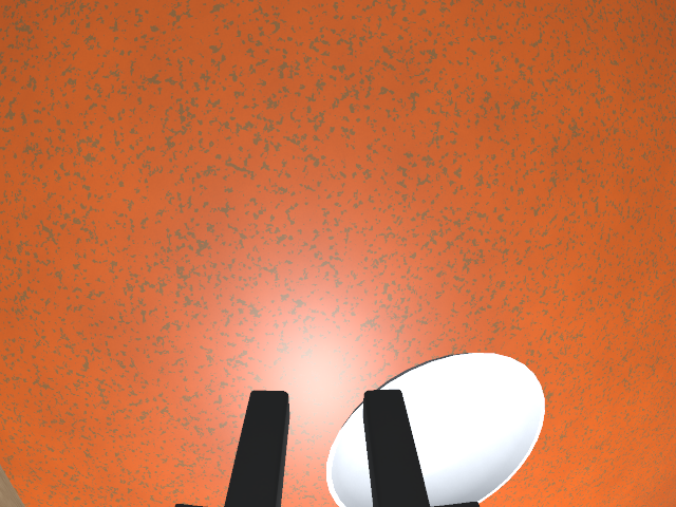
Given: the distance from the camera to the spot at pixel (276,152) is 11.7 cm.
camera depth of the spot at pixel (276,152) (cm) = 11.7
